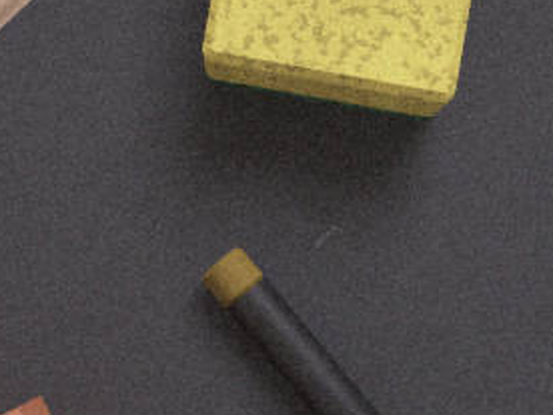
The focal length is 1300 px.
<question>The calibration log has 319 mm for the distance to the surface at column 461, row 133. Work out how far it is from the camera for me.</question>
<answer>319 mm.</answer>
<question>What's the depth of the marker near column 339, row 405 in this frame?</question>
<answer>Around 302 mm.</answer>
